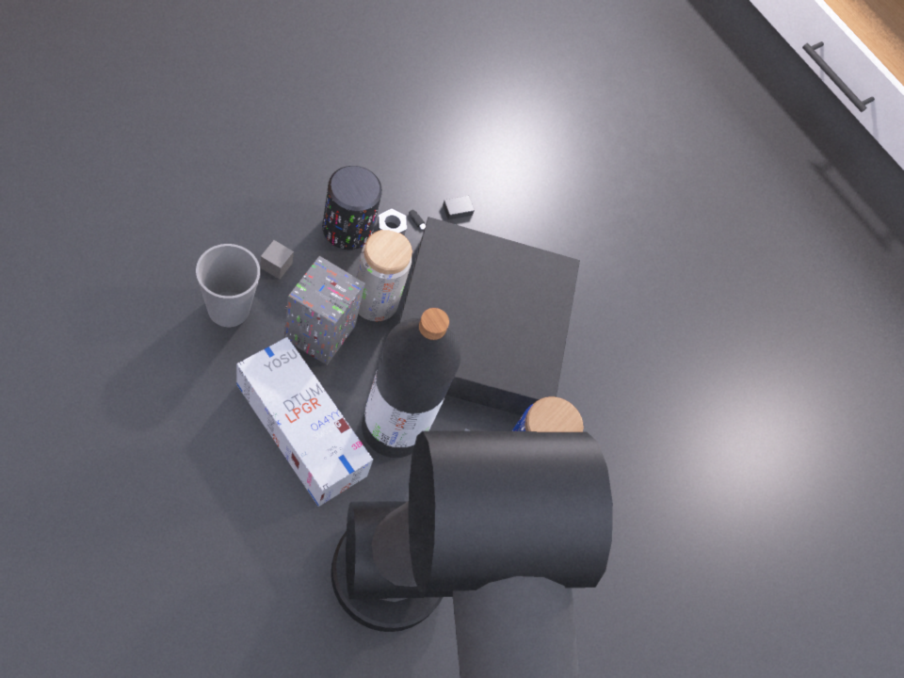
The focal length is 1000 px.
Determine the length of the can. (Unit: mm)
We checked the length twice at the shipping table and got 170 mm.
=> 170
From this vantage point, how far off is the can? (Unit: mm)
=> 1860
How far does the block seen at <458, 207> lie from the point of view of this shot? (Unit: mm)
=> 2064
